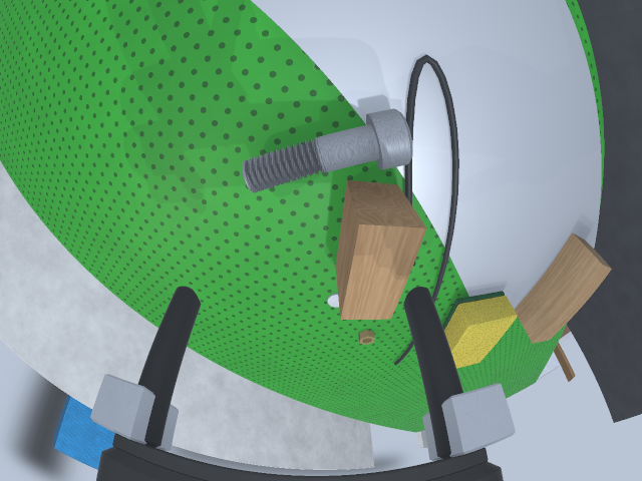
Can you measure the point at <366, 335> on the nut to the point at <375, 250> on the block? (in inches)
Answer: Around 6.3 inches.
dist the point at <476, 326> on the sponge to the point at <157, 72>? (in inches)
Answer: That's roughly 12.6 inches.
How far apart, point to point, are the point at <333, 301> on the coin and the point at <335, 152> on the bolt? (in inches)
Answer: About 5.6 inches, straight-line.
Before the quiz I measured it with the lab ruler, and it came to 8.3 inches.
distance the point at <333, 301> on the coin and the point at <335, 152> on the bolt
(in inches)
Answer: 8.3 inches, going by the figure you gave.
